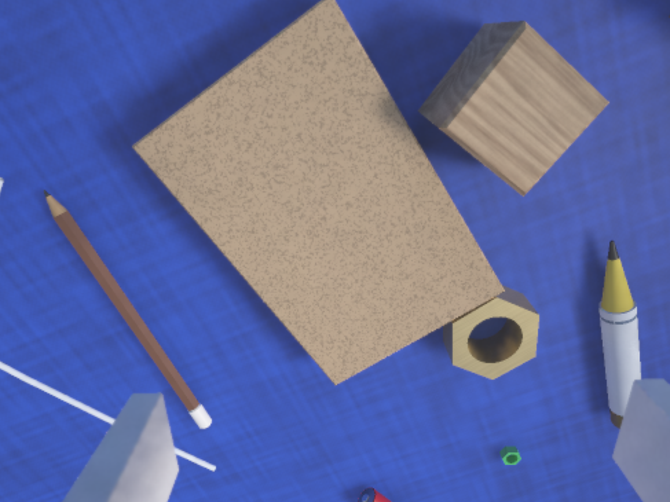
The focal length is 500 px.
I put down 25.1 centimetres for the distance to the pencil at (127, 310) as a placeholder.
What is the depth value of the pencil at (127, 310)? 22.6 centimetres
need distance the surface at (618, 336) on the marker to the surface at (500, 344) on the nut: 5.4 centimetres
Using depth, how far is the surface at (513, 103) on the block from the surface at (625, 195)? 9.5 centimetres
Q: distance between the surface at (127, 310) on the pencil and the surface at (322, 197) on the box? 10.7 centimetres
